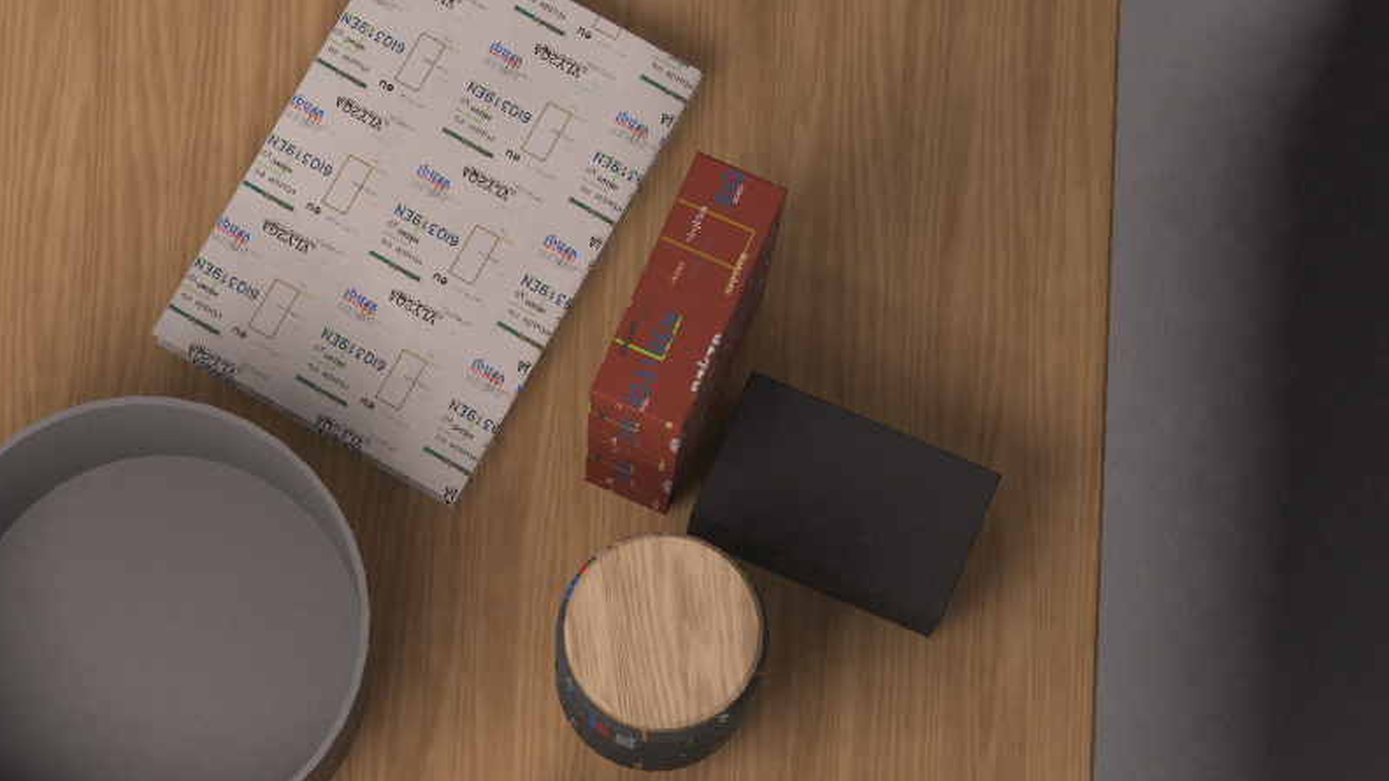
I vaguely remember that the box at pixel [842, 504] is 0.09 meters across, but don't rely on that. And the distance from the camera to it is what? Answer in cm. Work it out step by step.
Physical size ≈ 6.8 cm
Edges: (808, 585), (876, 423)
Size in pixels = √((876 - 808)² + (585 - 423)²) = 176 px
Focal length ≈ 3960 px
Distance from the camera = focal length × physical size / size in pixels = 3960 × 6.8 / 176 = 153.0 cm
